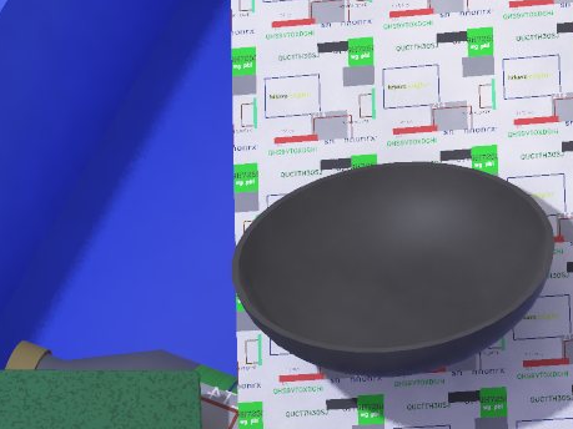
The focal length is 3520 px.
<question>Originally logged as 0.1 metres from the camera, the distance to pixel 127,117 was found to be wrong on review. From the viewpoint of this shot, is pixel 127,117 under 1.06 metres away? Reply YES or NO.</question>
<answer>NO</answer>
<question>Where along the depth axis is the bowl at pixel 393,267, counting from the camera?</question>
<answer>about 1.59 metres</answer>
